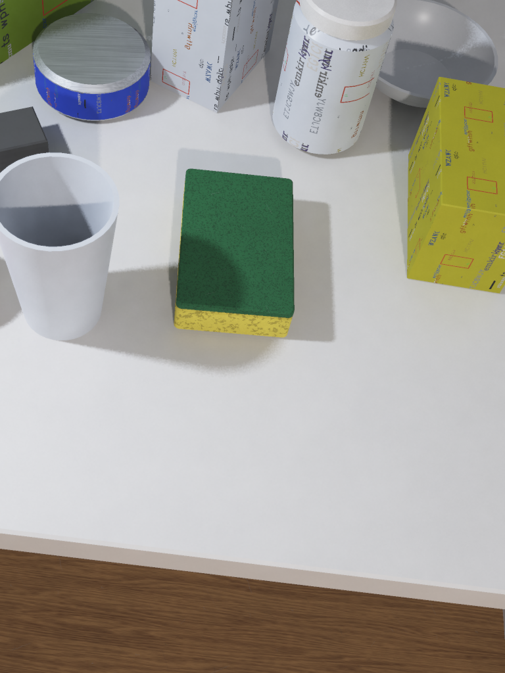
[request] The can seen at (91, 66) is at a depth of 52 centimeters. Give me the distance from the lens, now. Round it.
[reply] 52 centimeters
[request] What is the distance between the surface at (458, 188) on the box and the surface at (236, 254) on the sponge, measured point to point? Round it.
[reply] Around 12 centimeters
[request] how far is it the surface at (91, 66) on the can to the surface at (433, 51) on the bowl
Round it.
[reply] Around 23 centimeters
